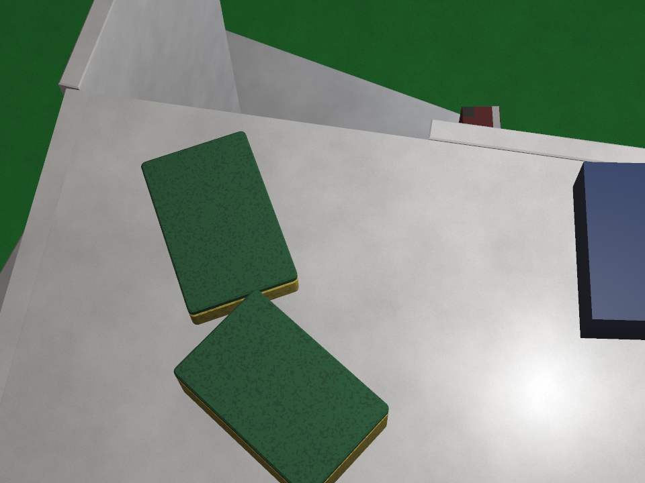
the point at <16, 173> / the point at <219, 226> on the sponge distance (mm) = 1711
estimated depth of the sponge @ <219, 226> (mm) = 631
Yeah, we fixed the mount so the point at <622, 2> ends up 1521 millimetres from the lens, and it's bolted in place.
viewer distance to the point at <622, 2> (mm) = 1521
